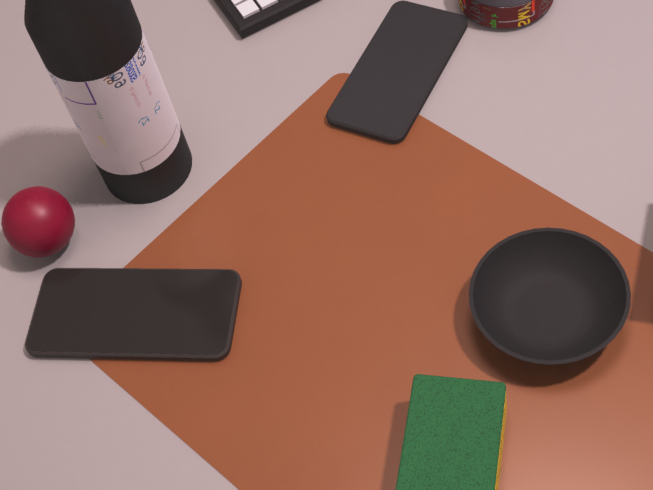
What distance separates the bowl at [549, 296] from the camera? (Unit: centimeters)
Measured from the camera, the bowl at [549, 296] is 83.6 cm away.

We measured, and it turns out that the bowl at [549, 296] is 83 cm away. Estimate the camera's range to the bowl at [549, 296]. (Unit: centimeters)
In camera coordinates, the bowl at [549, 296] has a depth of 83 cm.

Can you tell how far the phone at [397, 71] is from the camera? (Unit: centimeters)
The phone at [397, 71] sits 96.7 cm from the camera.

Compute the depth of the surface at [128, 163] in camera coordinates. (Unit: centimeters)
The camera is separated from the surface at [128, 163] by 89.6 cm.

